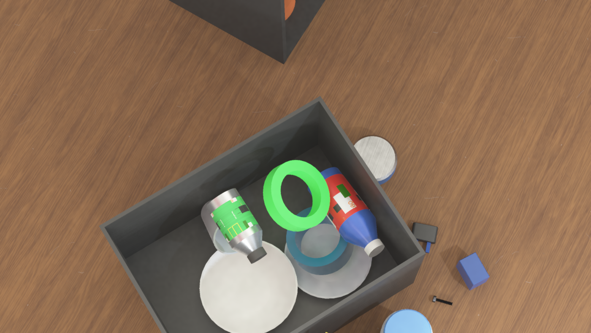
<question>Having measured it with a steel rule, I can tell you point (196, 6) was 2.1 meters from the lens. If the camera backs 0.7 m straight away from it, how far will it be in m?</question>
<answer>2.8</answer>
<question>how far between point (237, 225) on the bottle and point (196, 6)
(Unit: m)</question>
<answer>0.46</answer>
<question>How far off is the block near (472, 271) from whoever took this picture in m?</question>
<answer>1.95</answer>
